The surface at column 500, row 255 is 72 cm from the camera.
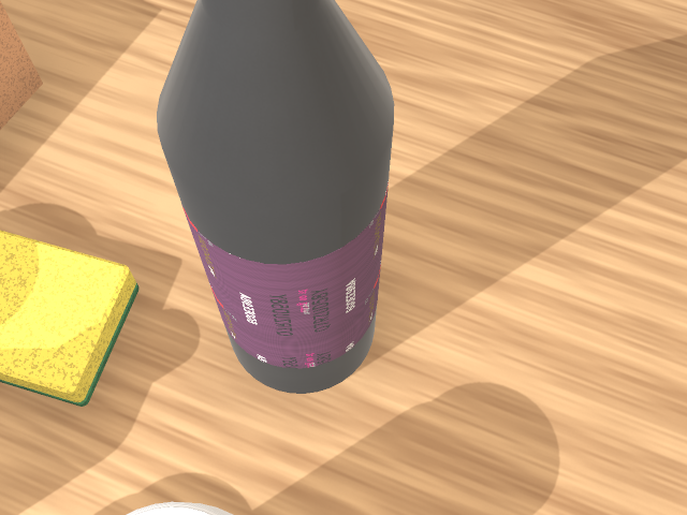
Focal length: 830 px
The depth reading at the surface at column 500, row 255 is 72 cm.
